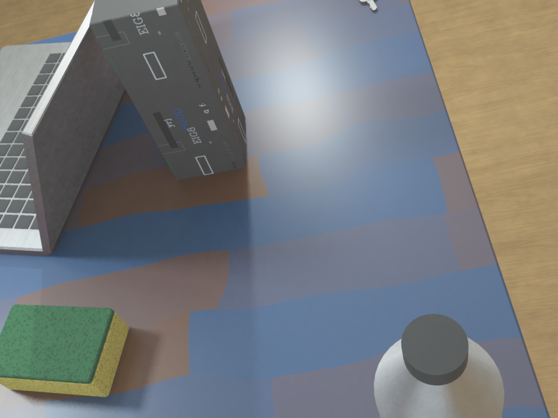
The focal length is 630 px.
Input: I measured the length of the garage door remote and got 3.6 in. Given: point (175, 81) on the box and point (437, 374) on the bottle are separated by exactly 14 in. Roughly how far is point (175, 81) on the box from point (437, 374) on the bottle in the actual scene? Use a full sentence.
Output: The distance from point (175, 81) on the box to point (437, 374) on the bottle is 14 in.
